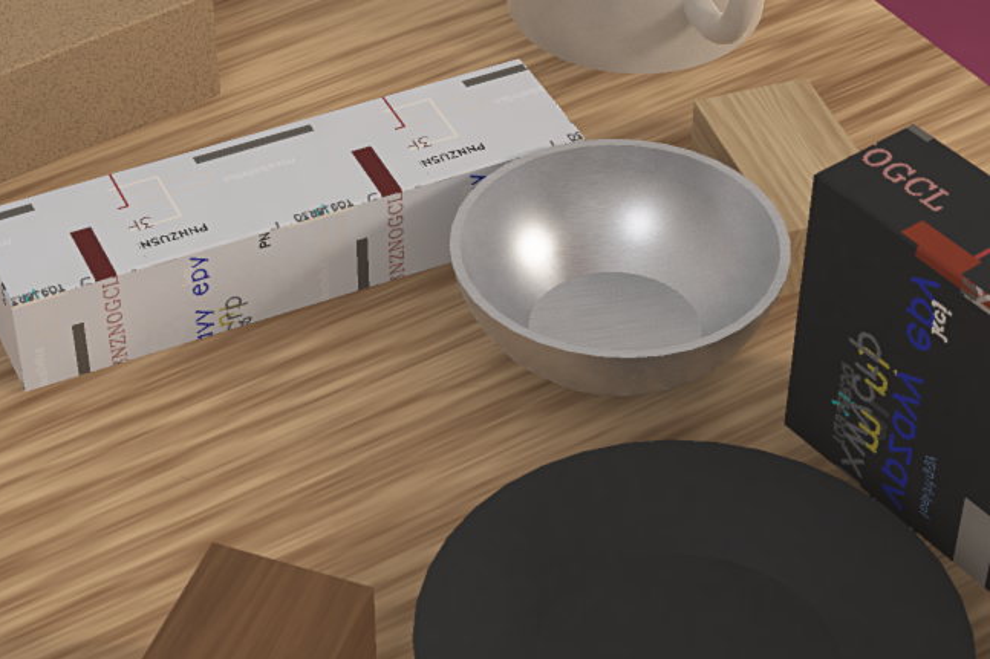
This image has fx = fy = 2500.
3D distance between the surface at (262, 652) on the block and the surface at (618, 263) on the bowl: 22 centimeters.
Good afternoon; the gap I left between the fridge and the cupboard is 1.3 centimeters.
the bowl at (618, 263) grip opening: 9.8 centimeters.
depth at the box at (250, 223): 75.7 centimeters.
